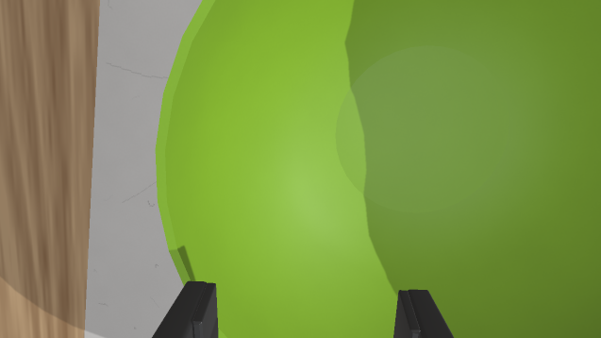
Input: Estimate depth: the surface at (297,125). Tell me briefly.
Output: It's roughly 207mm from the lens.
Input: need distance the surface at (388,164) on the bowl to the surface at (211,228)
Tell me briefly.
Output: It's about 93mm.
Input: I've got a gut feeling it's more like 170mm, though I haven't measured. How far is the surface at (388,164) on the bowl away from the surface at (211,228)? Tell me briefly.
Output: Around 93mm, point to point.
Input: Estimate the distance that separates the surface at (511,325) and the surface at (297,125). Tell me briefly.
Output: My estimate is 130mm.
